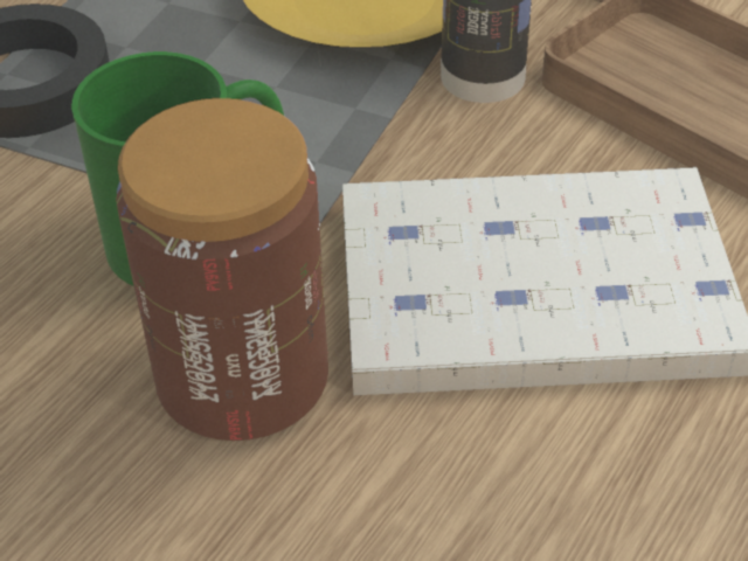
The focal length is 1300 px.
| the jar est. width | 0.085m |
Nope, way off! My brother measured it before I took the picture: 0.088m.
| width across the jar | 0.088m |
